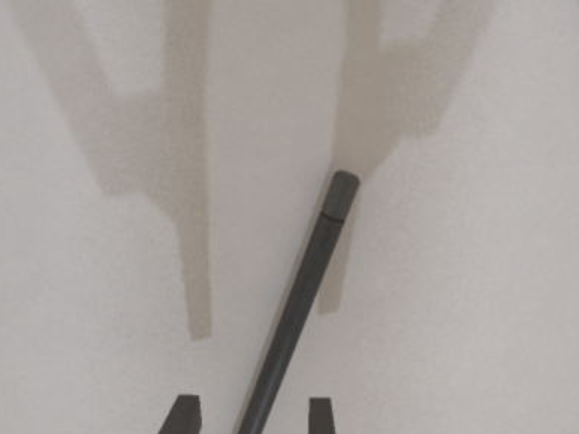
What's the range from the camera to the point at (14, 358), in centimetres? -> 13.2
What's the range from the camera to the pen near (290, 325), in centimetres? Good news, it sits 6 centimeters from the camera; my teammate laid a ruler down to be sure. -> 6
